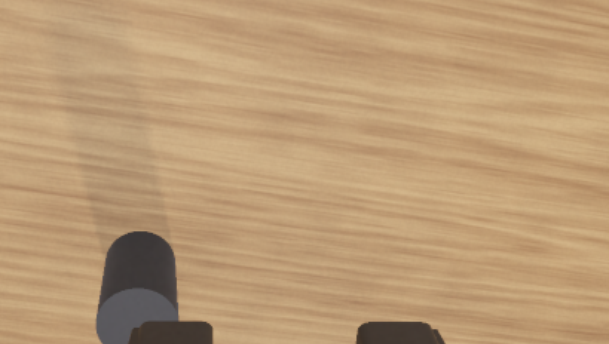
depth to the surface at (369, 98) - 17.2 centimeters.
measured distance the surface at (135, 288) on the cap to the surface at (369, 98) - 7.3 centimeters.
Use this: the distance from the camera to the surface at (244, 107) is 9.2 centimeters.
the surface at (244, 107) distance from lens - 9.2 centimeters.
